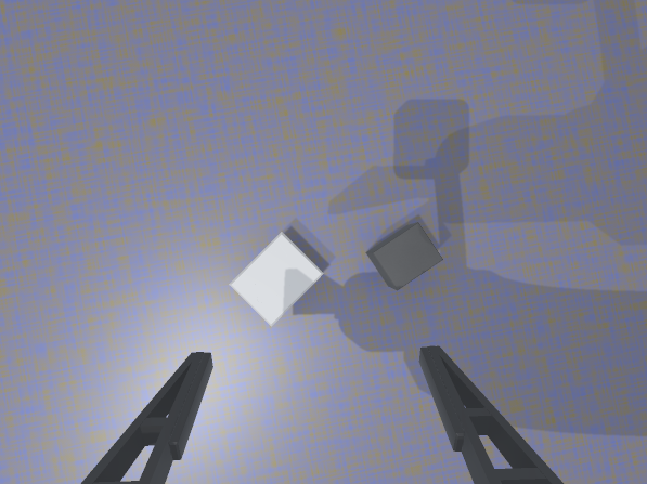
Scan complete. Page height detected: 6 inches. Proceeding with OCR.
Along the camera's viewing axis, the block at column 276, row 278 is 9 inches out.
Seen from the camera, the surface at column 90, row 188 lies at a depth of 10 inches.
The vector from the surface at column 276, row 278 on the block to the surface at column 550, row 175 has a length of 8 inches.
